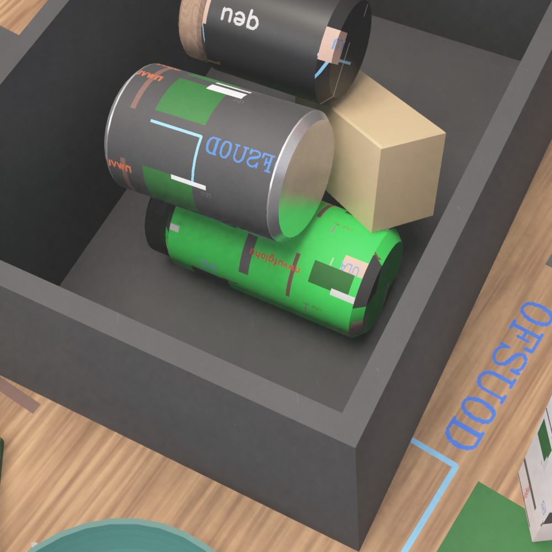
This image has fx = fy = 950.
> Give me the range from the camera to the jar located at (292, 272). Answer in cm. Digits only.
54.7
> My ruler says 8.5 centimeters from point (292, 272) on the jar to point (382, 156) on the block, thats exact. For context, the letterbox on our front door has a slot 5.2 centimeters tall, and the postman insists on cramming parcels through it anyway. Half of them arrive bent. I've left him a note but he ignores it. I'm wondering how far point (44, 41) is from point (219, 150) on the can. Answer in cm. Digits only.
11.6
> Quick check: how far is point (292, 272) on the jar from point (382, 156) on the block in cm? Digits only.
8.5
